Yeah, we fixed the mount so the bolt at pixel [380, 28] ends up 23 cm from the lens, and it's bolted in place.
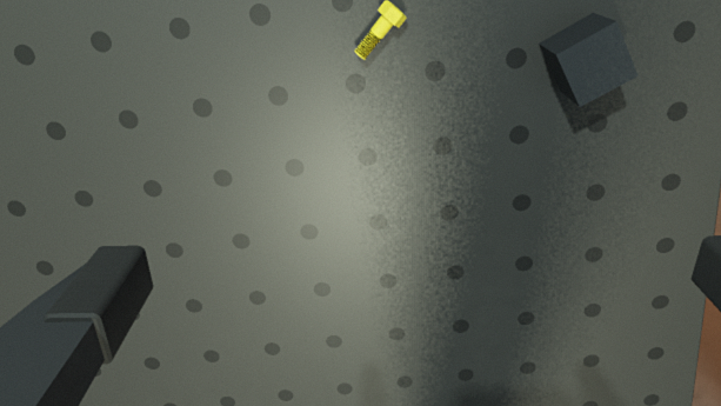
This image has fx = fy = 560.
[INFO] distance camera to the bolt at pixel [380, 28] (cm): 23
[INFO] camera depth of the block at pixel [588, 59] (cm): 22
